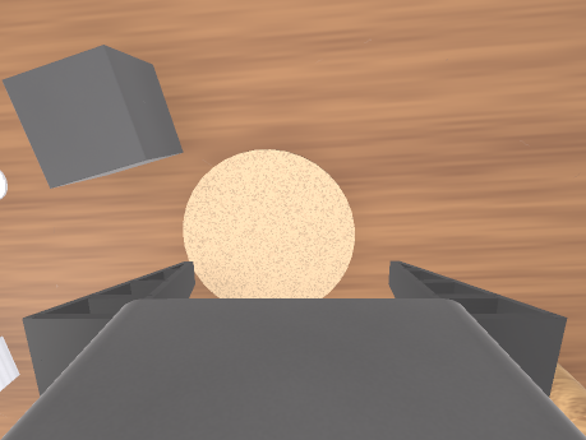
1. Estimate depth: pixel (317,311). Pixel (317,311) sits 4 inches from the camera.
4 inches
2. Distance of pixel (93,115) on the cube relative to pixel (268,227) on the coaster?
~5 inches
